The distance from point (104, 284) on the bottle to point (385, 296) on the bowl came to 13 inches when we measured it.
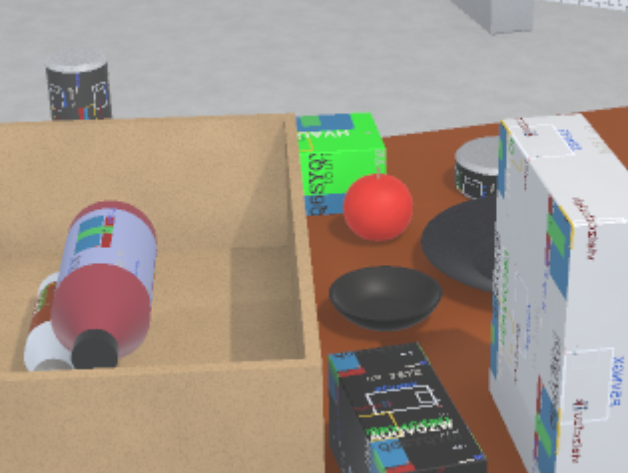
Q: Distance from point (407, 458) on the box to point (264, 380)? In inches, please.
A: 4.7 inches
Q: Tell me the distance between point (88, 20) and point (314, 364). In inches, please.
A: 150.6 inches
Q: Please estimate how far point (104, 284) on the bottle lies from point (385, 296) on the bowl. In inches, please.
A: 13 inches
